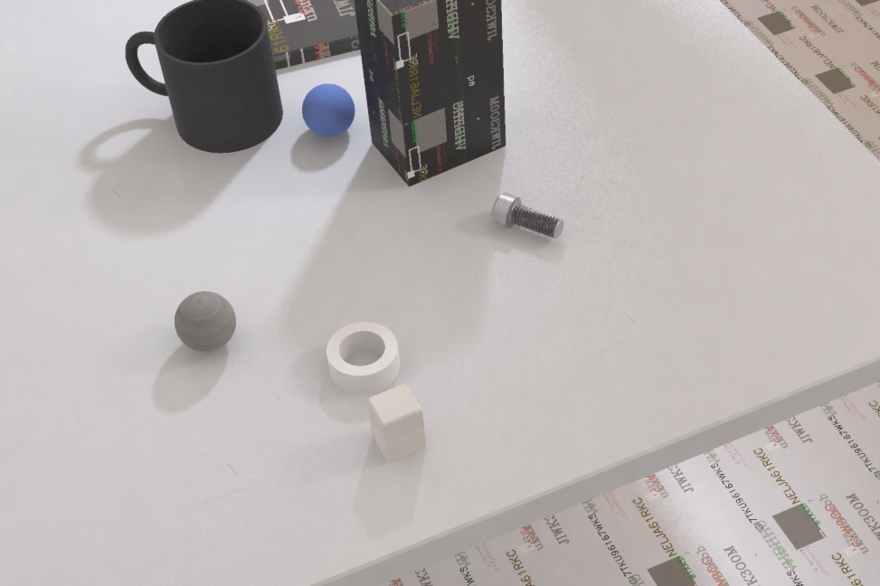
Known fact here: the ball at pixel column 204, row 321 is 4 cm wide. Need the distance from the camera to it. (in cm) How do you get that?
Real size = 4.0 cm (your figure)
Endpoints: (175, 321), (235, 321)
Size in pixels = 235 - 175 = 60 px
Focal length ~ 1410 px
Depth = focal length * real size / size in pixels = 1410 * 4.0 / 60 = 94.0 cm
